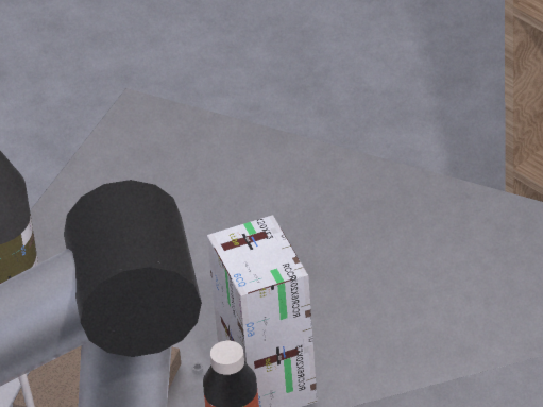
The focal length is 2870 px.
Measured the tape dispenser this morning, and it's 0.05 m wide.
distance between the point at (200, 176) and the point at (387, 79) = 1.45 m
